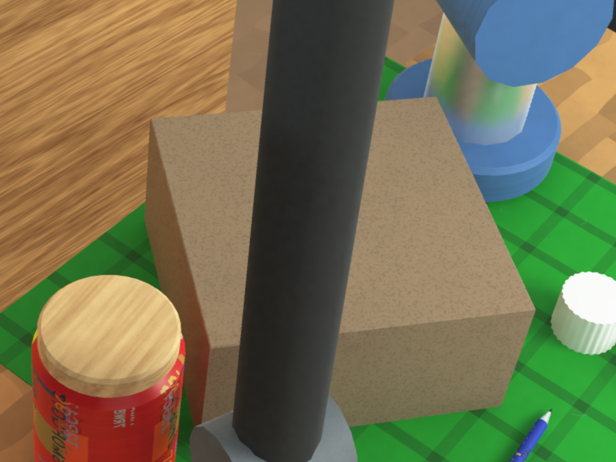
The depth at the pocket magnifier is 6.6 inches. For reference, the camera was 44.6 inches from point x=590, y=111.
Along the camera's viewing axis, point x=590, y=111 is 44.6 inches out.
